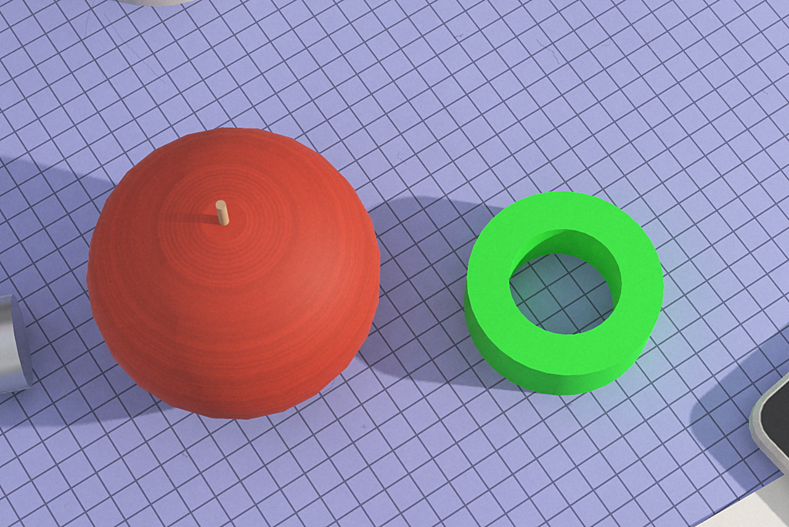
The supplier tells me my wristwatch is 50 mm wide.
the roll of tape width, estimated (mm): 55
